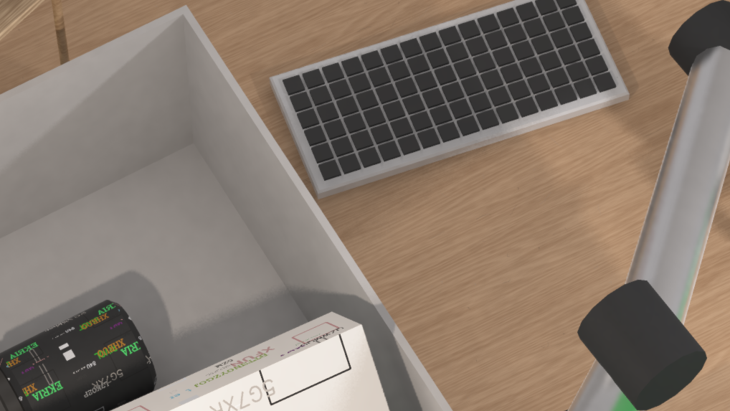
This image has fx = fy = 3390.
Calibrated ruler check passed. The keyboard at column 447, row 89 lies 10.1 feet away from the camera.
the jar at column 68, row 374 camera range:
9.4 feet
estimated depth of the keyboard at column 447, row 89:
10.1 feet
